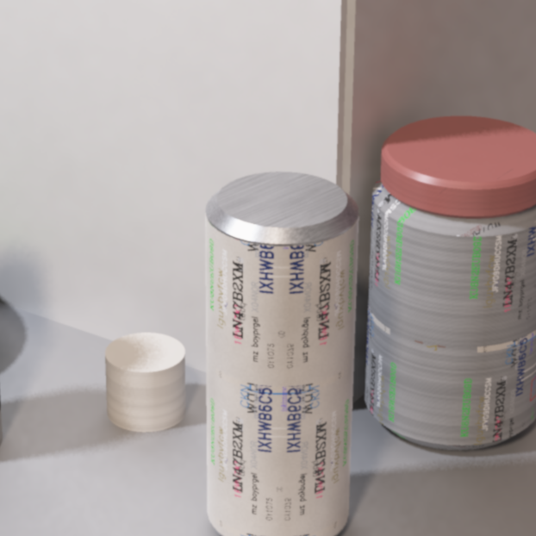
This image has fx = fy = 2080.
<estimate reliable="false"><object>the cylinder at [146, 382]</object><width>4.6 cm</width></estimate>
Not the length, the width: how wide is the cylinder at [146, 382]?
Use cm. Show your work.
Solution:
Depth ~ 83.7 cm
Edges: (106, 382), (185, 381)
Apparent span = sqrt((185 - 106)**2 + (382 - 381)**2) = 79 px
Physical span = depth * apparent span / focal length = 83.7 * 79 / 2080 = 3.2 cm
